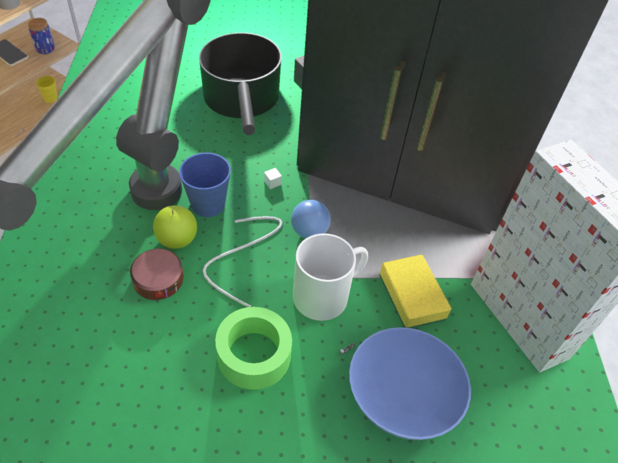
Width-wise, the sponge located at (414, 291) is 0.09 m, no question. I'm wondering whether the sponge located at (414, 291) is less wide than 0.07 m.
No
